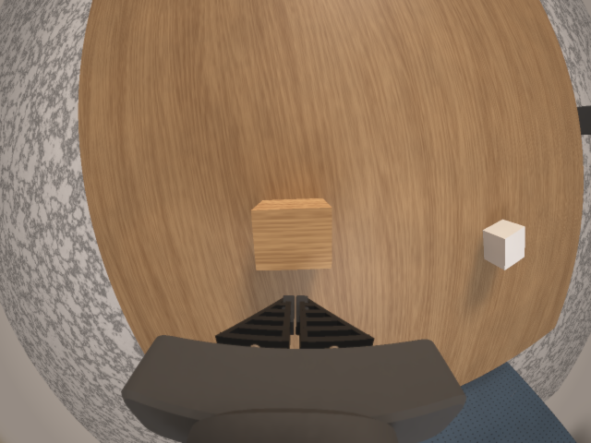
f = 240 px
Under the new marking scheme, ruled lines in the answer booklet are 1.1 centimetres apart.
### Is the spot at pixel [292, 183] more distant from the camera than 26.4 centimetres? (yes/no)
No

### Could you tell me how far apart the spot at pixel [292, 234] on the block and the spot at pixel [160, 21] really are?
Approx. 28.5 centimetres

